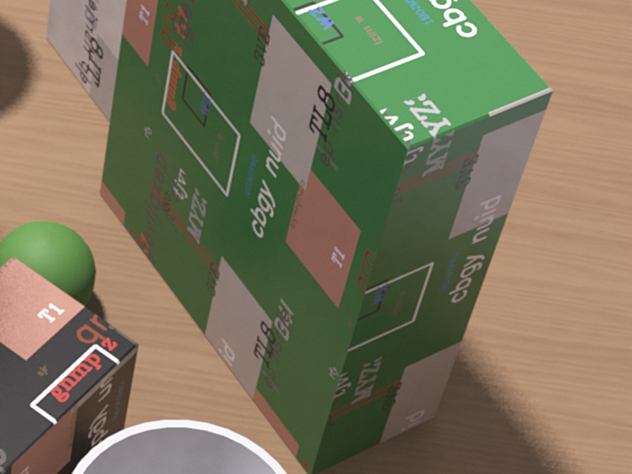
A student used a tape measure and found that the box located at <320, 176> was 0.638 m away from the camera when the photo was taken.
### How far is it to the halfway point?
0.319 m.

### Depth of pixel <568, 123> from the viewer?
Approx. 0.842 m.

